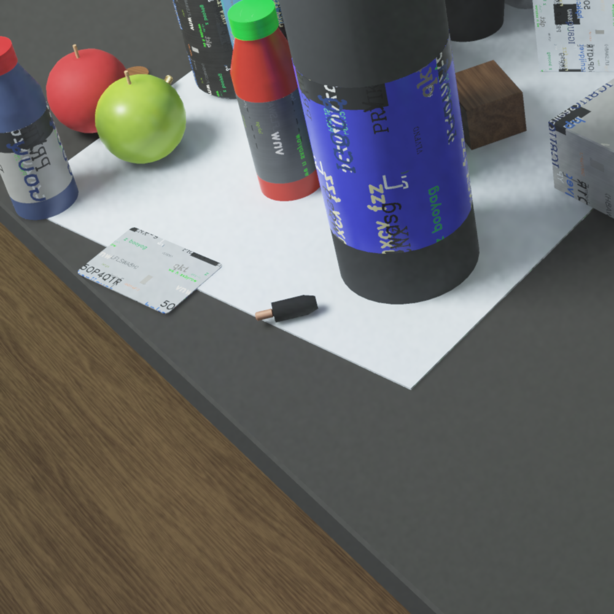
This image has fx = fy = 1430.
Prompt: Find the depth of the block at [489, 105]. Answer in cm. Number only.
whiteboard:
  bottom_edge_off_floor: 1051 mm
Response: 94.2

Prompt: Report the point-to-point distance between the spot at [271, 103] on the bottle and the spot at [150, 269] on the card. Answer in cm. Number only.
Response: 13.3

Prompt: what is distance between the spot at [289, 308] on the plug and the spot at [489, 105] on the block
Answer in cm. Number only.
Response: 20.6

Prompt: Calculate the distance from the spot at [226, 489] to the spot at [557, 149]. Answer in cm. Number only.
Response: 87.1

